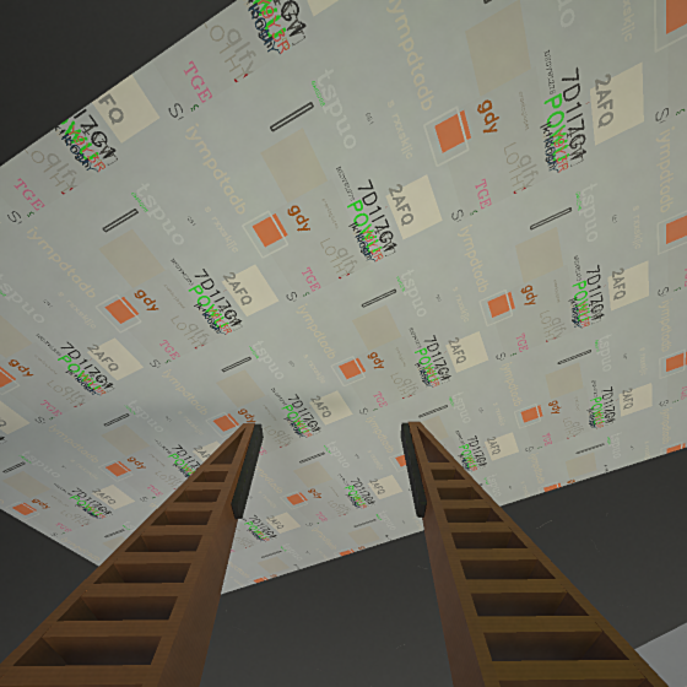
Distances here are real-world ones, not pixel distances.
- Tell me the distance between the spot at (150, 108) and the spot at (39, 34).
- 24 millimetres.
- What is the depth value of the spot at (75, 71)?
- 82 millimetres.
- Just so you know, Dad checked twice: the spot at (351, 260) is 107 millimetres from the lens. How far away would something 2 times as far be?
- 214 millimetres.
